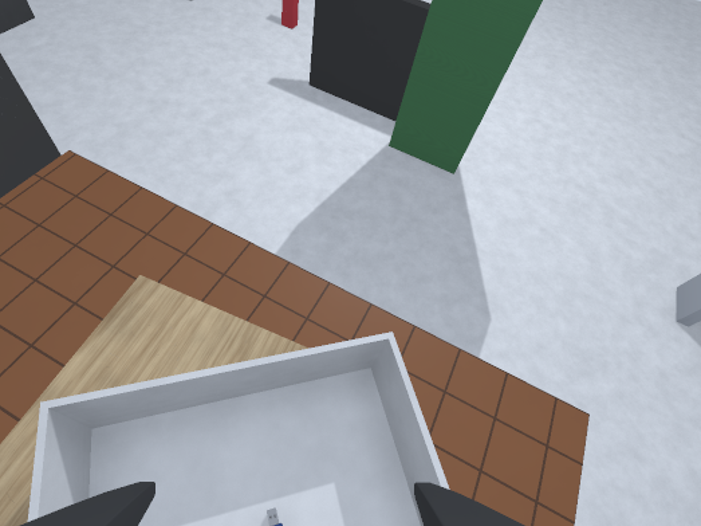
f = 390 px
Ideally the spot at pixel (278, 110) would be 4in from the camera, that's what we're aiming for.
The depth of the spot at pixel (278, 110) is 71in.
